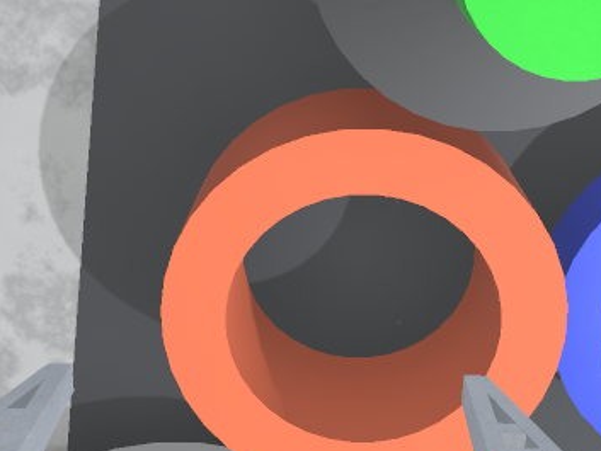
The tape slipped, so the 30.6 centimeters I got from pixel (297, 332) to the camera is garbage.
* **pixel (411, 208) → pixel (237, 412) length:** 8.4 centimeters
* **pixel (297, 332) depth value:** 29.8 centimeters
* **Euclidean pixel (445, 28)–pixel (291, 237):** 16.4 centimeters
